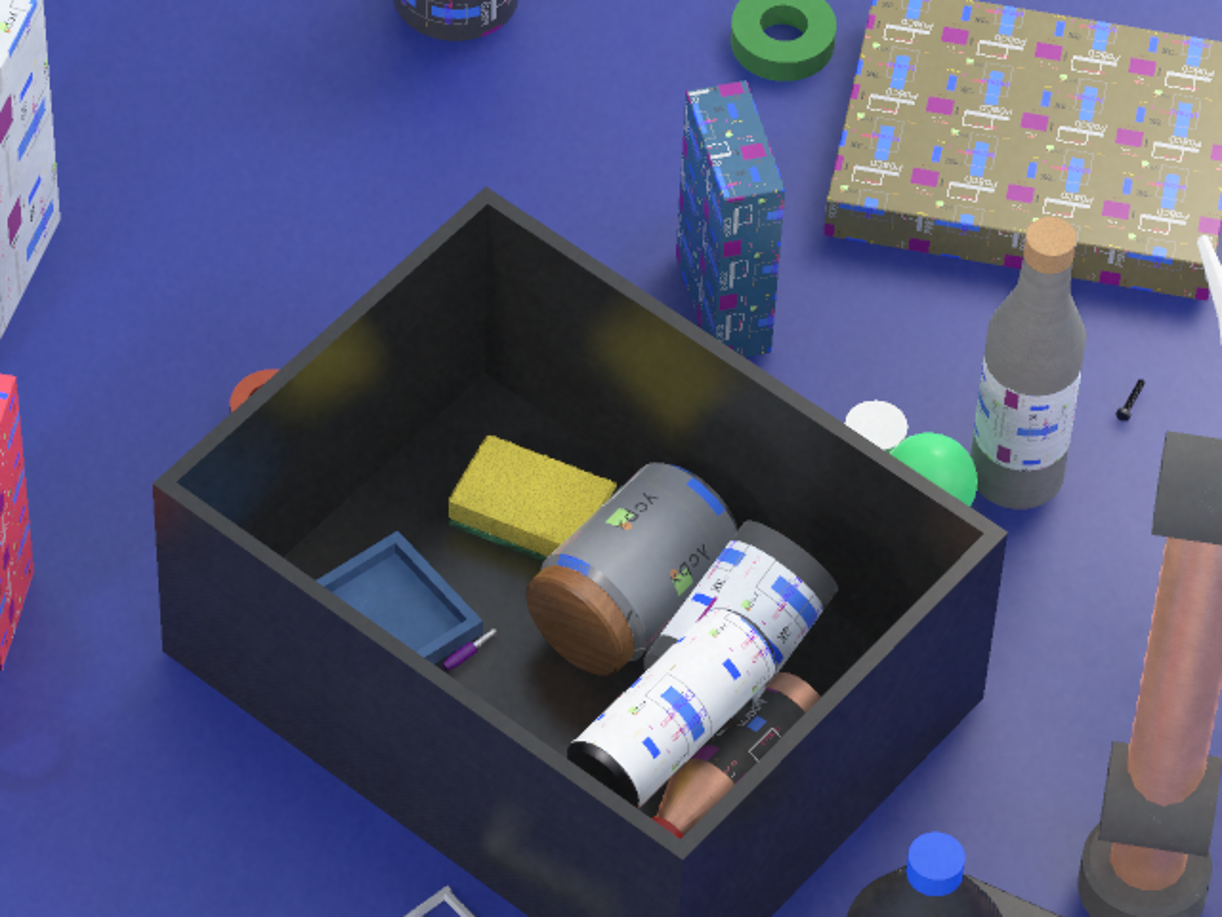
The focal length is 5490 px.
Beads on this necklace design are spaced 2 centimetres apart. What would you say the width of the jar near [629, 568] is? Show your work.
Distance from the camera ~ 330.3 cm
Endpoints: (586, 521), (677, 612)
Span in the image = sqrt((677 - 586)**2 + (612 - 521)**2) = 129 px
True span = distance from the camera * span in the image / focal length = 330.3 * 129 / 5490 = 7.8 cm
